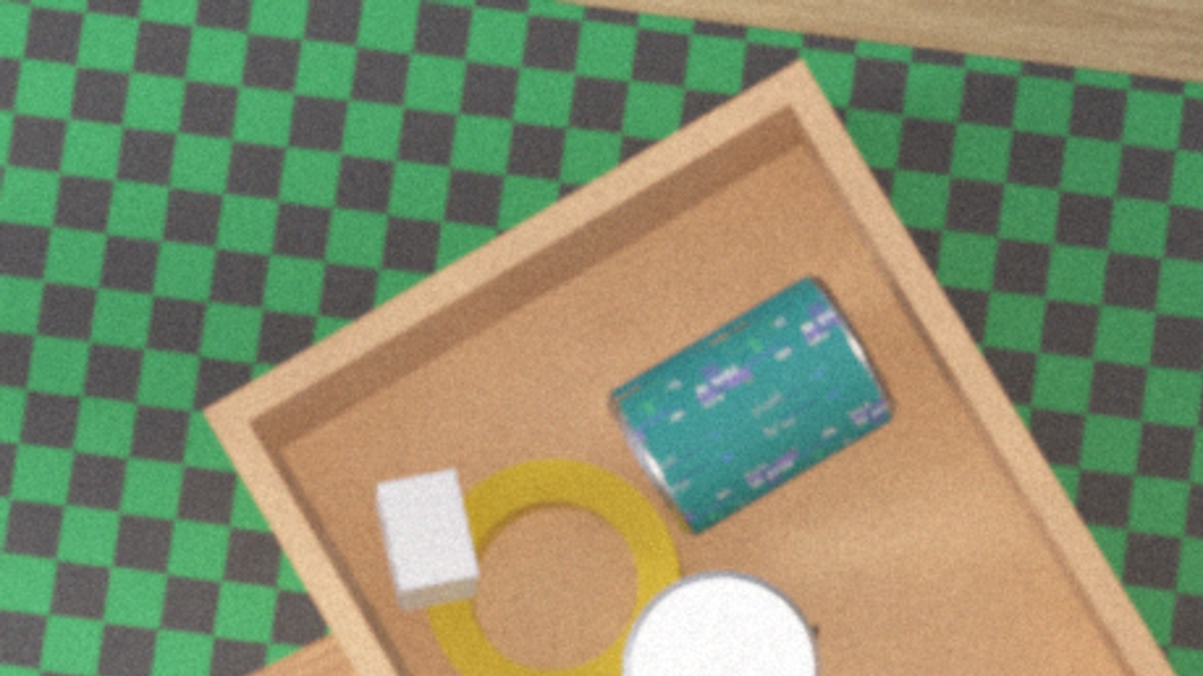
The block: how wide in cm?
Looks like 4 cm.
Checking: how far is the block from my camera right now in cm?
Roughly 168 cm from the viewpoint.
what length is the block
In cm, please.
close to 5 cm
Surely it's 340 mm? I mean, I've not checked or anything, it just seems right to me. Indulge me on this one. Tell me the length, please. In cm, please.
Maybe 5 cm.
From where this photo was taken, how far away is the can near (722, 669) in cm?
Roughly 168 cm.
